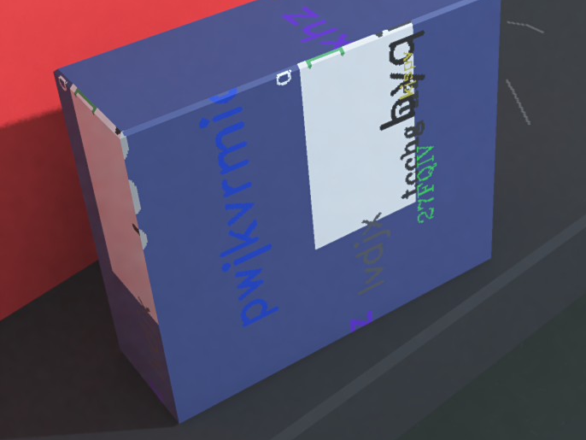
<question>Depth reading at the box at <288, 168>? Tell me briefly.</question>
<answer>Somewhere near 0.236 m.</answer>
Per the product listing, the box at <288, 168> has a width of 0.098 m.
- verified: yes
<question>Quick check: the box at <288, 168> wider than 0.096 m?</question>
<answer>Yes</answer>
